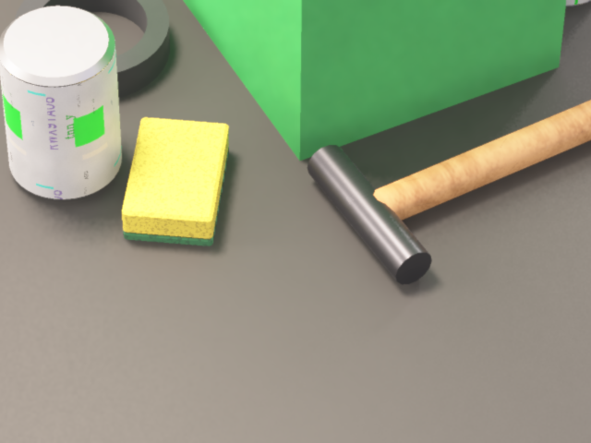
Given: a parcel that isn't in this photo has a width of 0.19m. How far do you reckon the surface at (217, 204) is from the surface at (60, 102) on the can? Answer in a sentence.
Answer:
A string stretched from the surface at (60, 102) on the can to the surface at (217, 204) would measure 0.13m.
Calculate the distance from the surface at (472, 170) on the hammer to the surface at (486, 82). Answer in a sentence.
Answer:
The vector from the surface at (472, 170) on the hammer to the surface at (486, 82) has a length of 0.1m.
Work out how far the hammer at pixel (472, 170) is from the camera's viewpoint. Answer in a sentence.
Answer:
Along the camera's viewing axis, the hammer at pixel (472, 170) is 1.7m out.
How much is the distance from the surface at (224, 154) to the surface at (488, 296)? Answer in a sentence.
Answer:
Going straight from the surface at (224, 154) to the surface at (488, 296) covers 0.2m.
